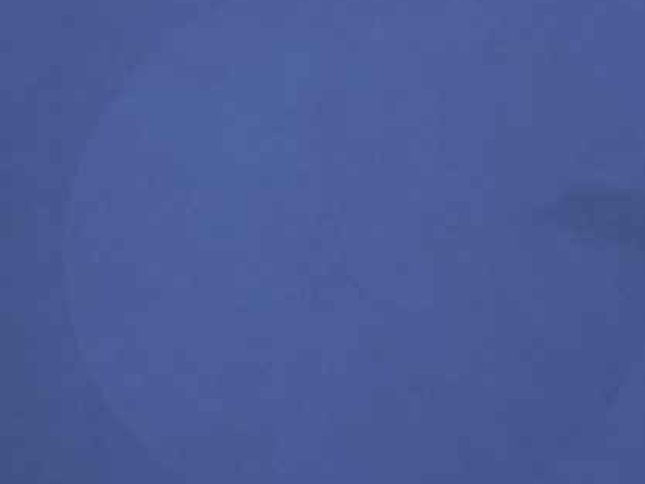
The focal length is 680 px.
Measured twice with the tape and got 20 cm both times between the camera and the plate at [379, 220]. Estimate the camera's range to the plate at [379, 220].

20 cm

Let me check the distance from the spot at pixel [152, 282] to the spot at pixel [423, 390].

roughly 8.3 cm

